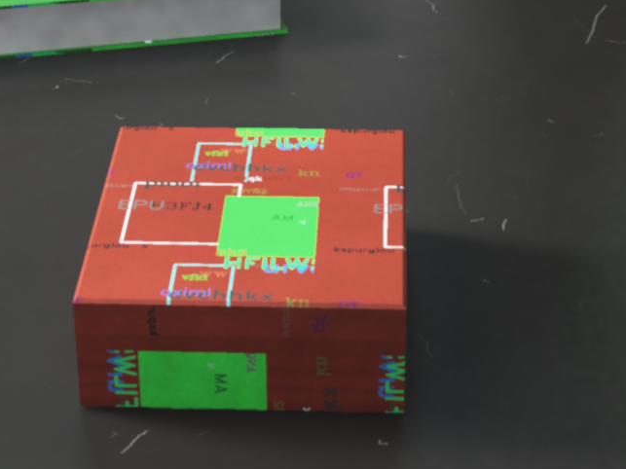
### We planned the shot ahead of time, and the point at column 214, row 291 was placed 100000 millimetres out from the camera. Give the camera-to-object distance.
It looks closer to 426 millimetres, so I'd double-check that 100000 millimetres.

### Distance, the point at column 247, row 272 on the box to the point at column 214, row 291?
10 millimetres

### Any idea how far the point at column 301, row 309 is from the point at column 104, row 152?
140 millimetres

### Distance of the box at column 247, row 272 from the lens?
433 millimetres

